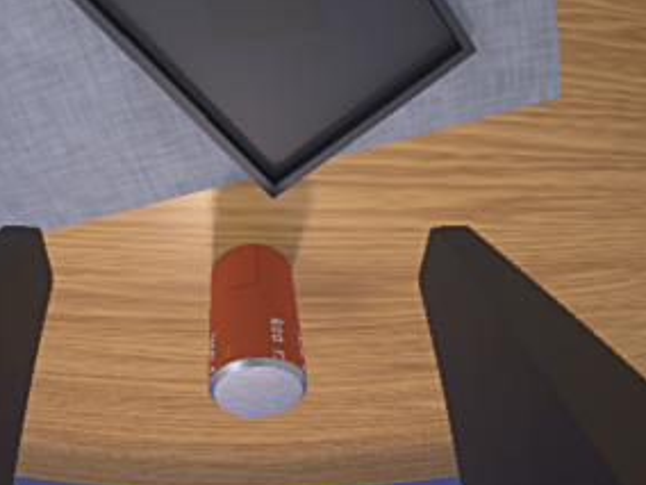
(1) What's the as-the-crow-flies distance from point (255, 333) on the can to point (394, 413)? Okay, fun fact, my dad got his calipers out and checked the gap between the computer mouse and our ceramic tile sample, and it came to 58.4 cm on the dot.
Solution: 32.5 cm
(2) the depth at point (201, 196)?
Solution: 39.2 cm
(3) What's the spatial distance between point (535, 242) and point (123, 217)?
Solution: 35.6 cm
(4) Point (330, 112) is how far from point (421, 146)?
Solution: 7.7 cm
